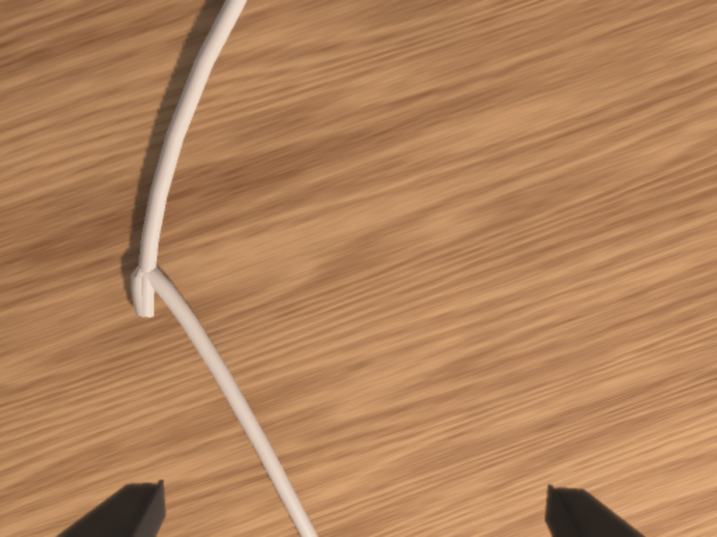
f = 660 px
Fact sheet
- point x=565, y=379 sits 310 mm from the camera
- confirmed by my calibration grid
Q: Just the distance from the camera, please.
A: 310 mm
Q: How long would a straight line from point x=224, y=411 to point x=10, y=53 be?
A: approx. 172 mm
